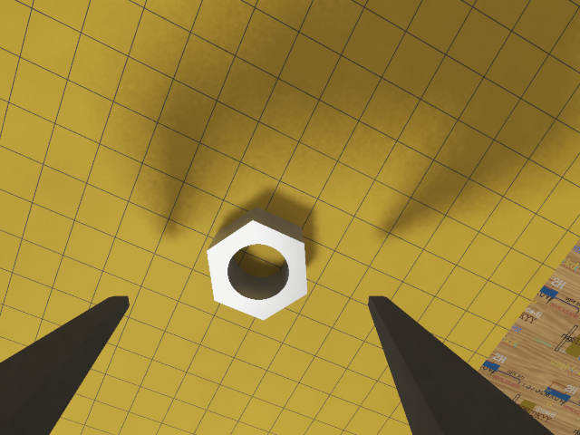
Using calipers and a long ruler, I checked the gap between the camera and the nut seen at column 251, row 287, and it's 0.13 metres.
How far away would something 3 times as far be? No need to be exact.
0.39 metres
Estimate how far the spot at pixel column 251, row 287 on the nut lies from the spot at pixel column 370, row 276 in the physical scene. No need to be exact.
roughly 0.05 metres
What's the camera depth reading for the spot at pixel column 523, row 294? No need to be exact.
roughly 0.14 metres
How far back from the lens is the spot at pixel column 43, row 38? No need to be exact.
roughly 0.11 metres
